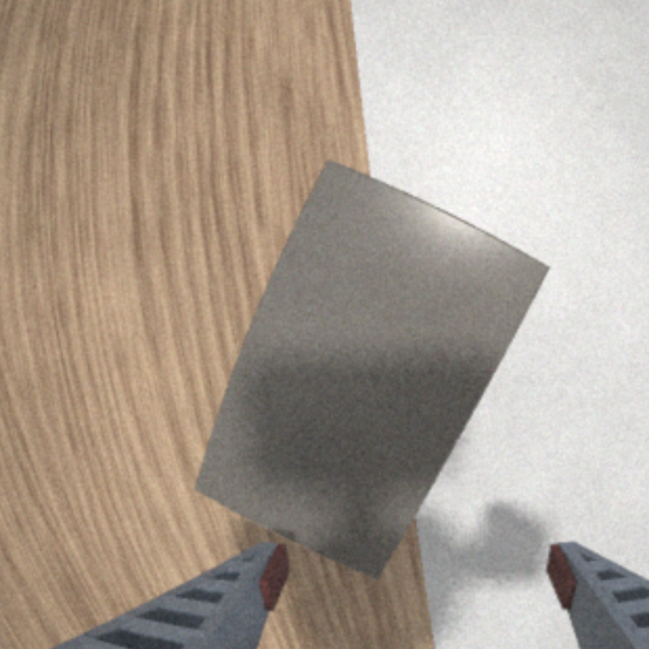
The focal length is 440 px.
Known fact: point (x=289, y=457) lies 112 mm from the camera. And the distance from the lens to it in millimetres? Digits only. 112
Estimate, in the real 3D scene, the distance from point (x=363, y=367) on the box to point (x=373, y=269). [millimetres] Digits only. 24
